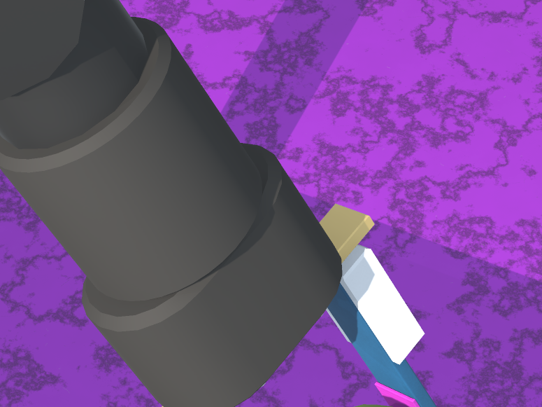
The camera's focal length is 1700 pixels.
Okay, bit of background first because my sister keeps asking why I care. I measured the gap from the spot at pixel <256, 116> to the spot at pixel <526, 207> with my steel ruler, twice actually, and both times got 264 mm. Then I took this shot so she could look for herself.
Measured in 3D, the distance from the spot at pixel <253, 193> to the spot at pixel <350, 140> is 1123 mm.
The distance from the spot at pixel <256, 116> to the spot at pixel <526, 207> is 264 mm.
